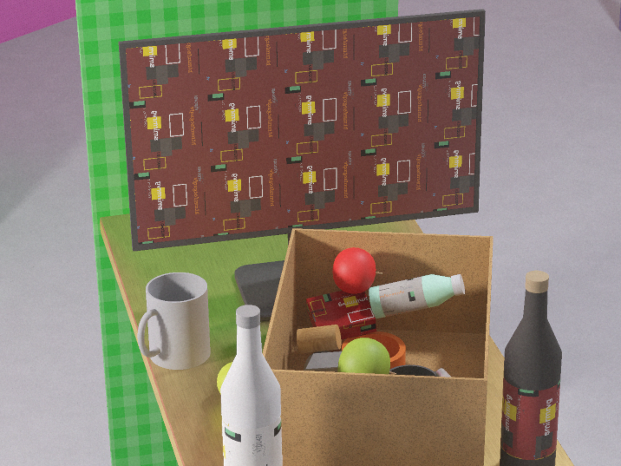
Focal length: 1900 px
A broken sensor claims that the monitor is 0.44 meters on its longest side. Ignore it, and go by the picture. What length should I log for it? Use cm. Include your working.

Depth ≈ 288.9 cm
Opposite edges: (126, 150), (481, 118)
Size in the image = √((481 - 126)² + (150 - 118)²) = 356 px
True size = depth × size in the image / focal length = 288.9 × 356 / 1900 = 54.1 cm
